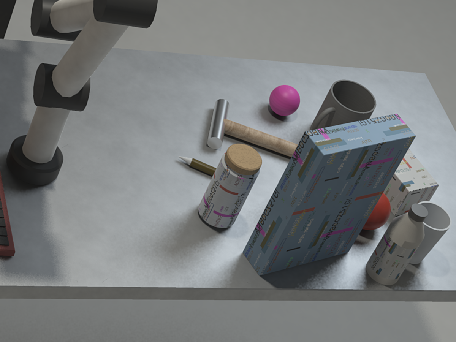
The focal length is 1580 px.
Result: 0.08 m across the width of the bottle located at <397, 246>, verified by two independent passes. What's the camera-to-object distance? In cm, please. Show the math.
Real size = 8.0 cm (as stated)
Edge pixels: (384, 234), (414, 252)
Apparent size = sqrt((414 - 384)^2 + (252 - 234)^2) = 35 px
Depth = focal length * real size / apparent size = 1580 * 8.0 / 35 = 361.1 cm
